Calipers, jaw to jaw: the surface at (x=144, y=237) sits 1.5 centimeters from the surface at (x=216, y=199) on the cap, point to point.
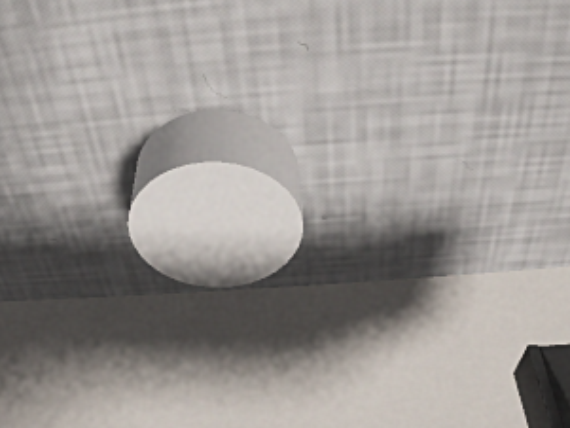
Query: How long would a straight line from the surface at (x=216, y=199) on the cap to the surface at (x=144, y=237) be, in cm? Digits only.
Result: 1.5
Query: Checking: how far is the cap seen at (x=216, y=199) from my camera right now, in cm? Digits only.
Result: 12
